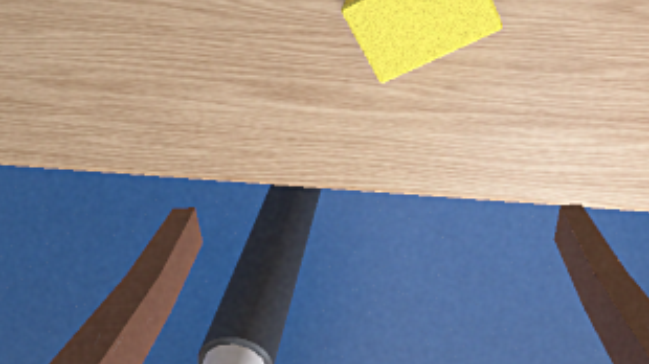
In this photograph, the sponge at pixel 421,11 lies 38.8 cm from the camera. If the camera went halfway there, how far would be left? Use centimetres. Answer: 19.4 cm.
